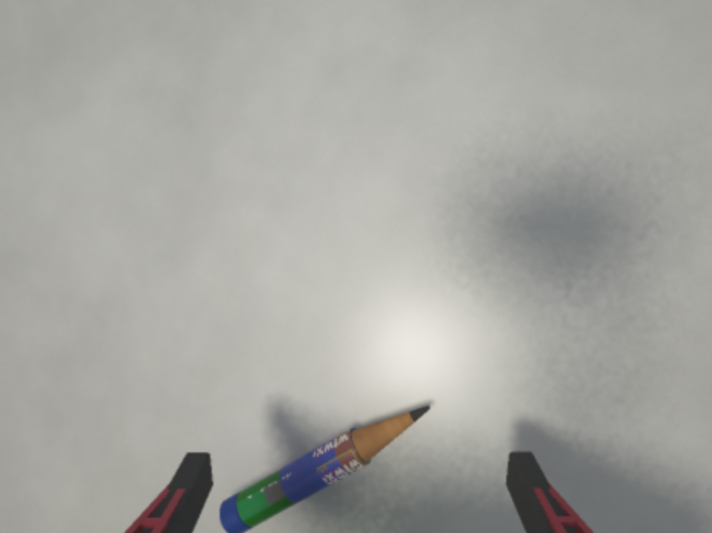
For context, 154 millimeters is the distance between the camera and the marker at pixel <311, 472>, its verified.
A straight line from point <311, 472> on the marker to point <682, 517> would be 116 millimeters long.
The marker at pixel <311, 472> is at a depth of 154 millimeters.
